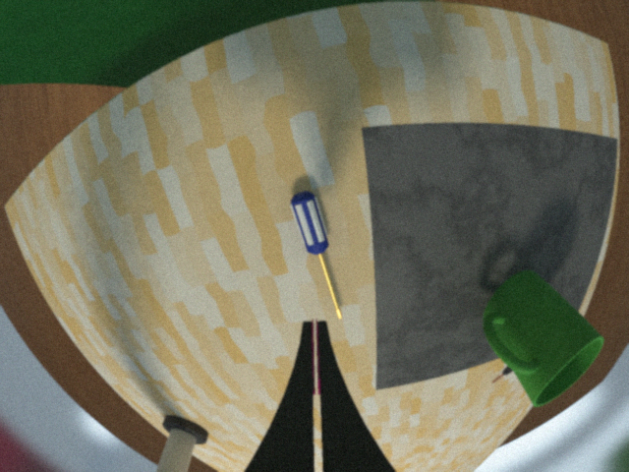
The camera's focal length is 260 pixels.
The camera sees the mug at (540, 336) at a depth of 142mm.
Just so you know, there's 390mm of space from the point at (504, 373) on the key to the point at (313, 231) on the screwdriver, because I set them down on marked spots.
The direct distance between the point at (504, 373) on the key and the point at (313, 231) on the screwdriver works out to 390mm.
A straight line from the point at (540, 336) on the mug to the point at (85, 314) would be 544mm long.
